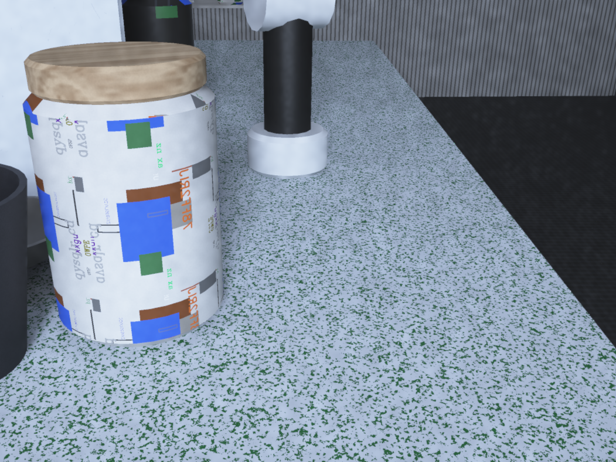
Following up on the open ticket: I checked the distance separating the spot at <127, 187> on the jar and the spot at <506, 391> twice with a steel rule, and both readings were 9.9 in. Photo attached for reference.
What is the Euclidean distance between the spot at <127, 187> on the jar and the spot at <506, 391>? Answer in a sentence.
I get 9.9 in.
